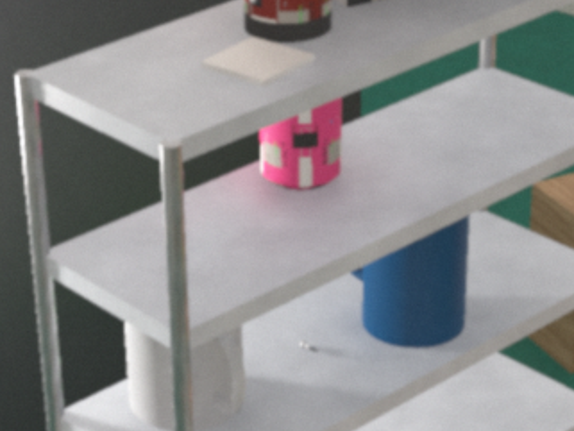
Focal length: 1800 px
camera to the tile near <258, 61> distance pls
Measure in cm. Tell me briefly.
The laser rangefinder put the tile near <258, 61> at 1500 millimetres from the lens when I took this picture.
The answer is 150 centimetres.
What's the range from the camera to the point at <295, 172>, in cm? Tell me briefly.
It's 166.5 centimetres away.
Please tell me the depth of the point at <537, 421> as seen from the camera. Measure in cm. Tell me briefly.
That's 194.6 centimetres.
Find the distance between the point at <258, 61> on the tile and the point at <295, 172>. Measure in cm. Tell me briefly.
I get 18.9 centimetres.
